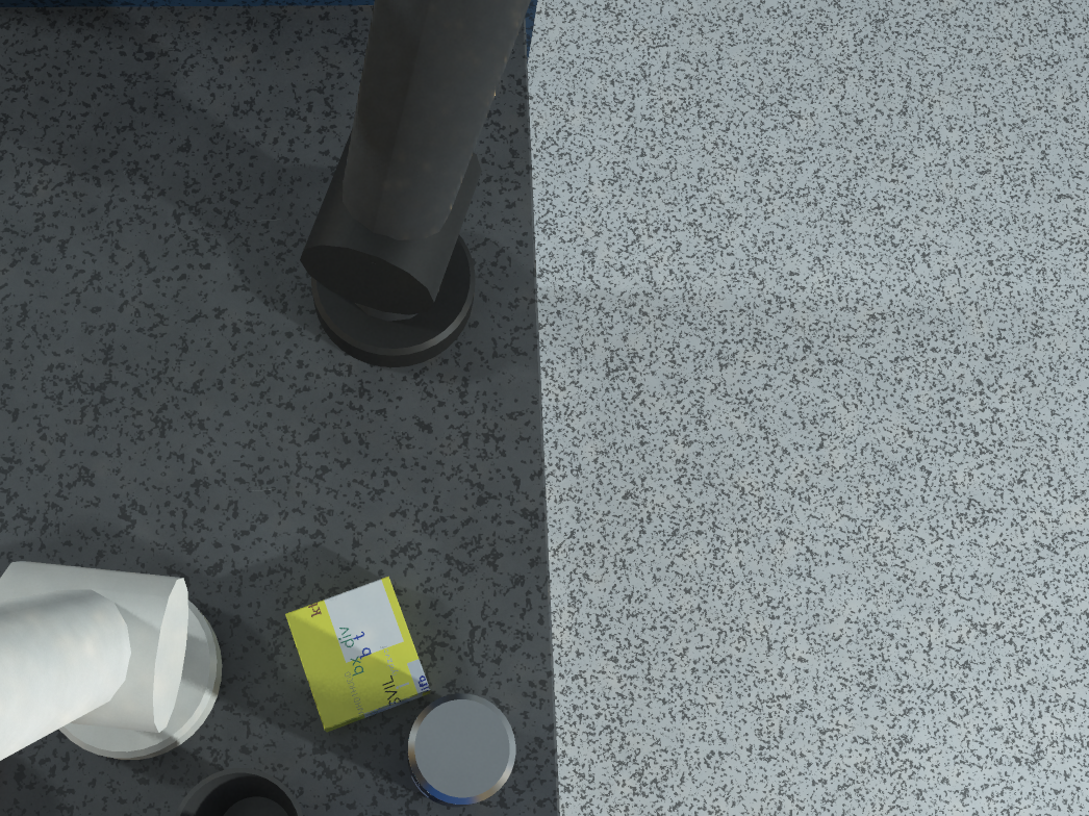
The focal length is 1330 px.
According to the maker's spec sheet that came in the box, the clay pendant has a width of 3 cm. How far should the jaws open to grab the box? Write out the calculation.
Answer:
Depth ≈ 91.8 cm
Opposite edges: (305, 673), (409, 635)
Size in pixels = √((409 - 305)² + (673 - 635)²) = 111 px
Physical size = depth · size in pixels / focal length = 91.8 · 111 / 1330 = 7.7 cm
